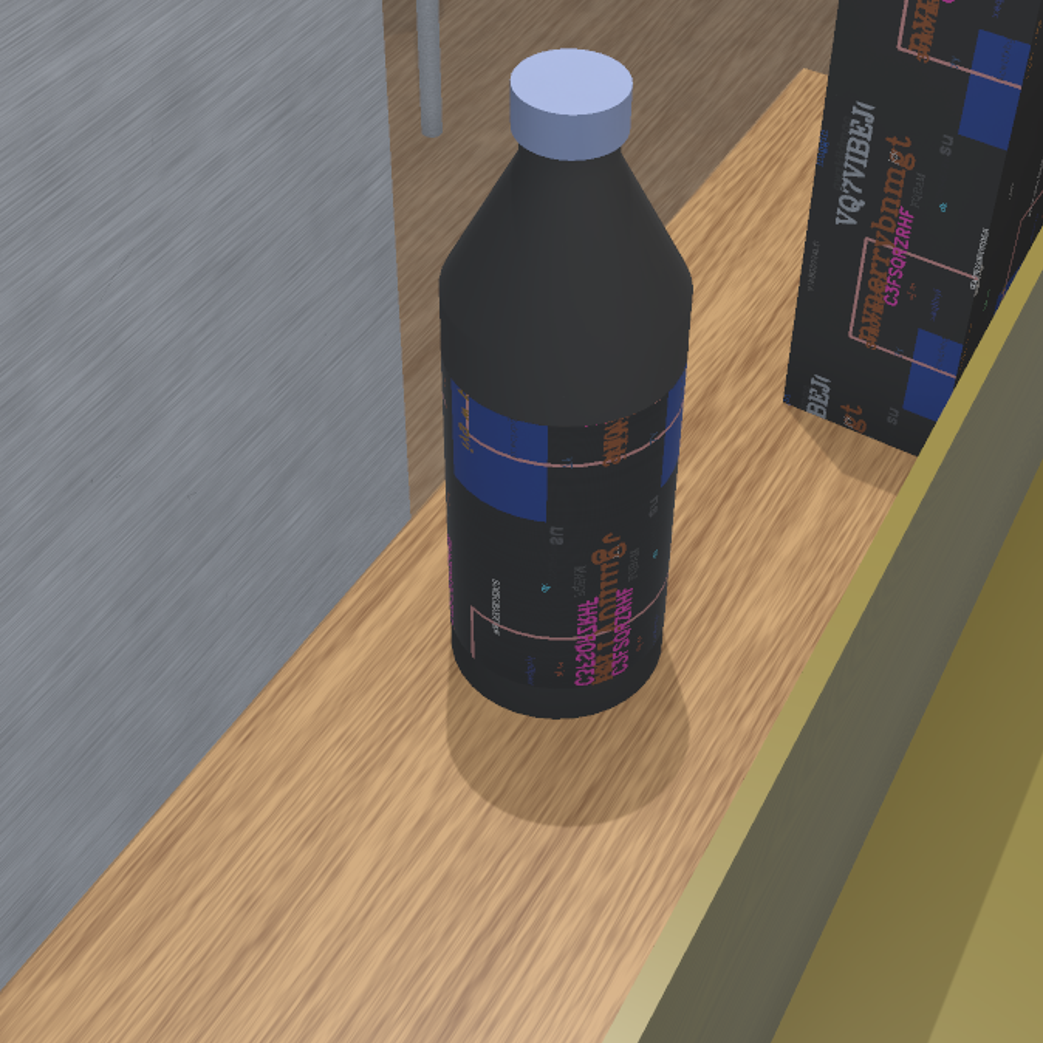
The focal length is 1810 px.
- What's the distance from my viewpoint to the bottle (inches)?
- 18.6 inches.
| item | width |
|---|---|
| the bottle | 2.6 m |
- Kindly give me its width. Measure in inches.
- That 2.6 m doesn't fit this picture. I'd estimate 2.6 inches.
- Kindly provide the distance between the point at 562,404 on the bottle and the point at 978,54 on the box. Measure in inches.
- 7 inches.
